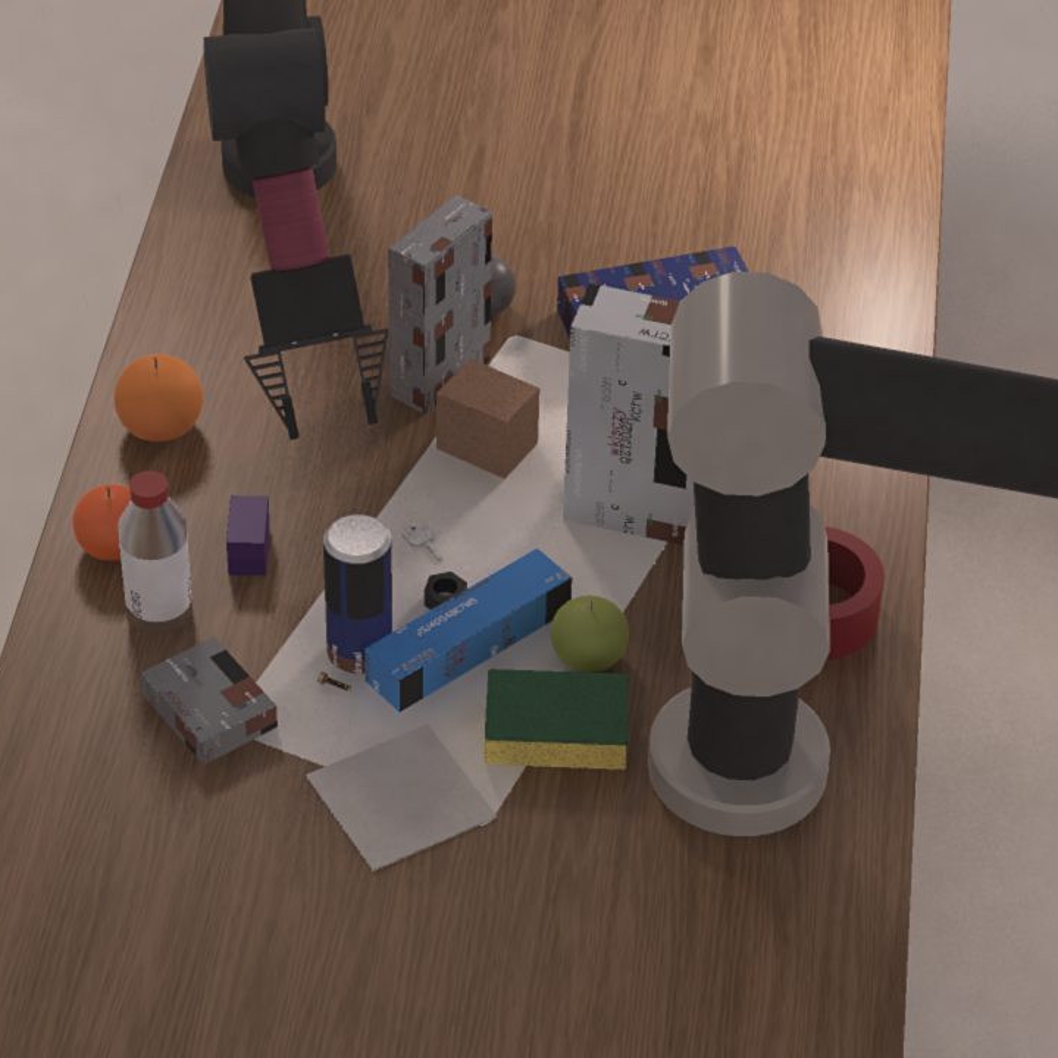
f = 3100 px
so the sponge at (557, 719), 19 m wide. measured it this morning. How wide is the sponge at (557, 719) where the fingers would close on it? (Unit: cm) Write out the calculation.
19 m can't be right, so I'll go by the picture.
Depth: about 241.5 cm
Endpoints: (555, 766), (558, 672)
Span in pixels = sqrt((558 - 555)^2 + (766 - 672)^2) = 94 px
Real span = depth * span in pixels / focal length = 241.5 * 94 / 3100 = 7.3 cm
